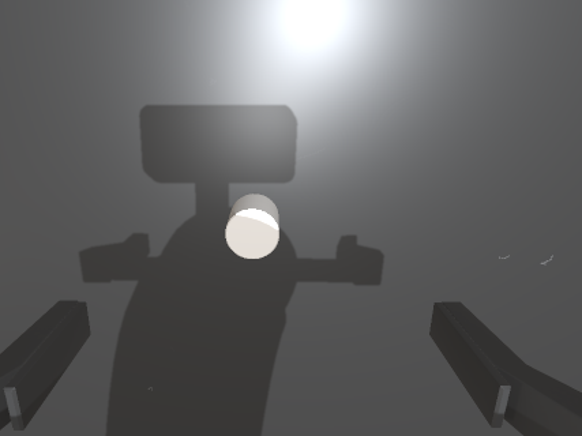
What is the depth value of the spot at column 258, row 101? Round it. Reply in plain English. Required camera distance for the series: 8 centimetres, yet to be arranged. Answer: The spot at column 258, row 101 sits about 18 centimetres away.
